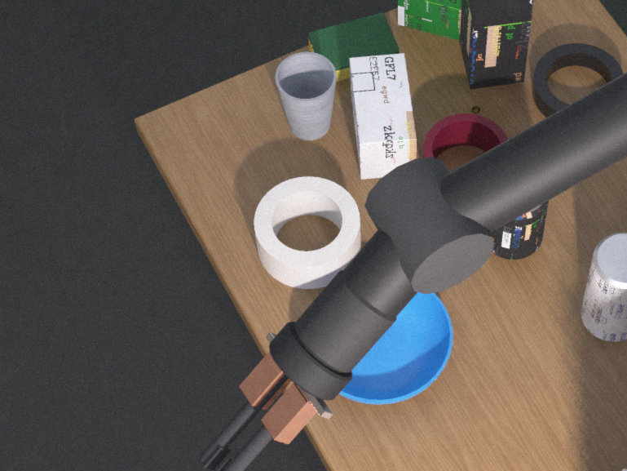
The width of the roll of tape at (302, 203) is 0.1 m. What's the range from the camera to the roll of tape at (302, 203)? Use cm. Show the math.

Physical span: about 10.0 cm (from the question)
Opposite edges: (255, 235), (360, 230)
Span in the image = sqrt((360 - 255)^2 + (235 - 230)^2) = 105 px
Focal length: about 1530 px
Distance from the camera = focal length * physical span / span in the image = 1530 * 10.0 / 105 = 145.7 cm
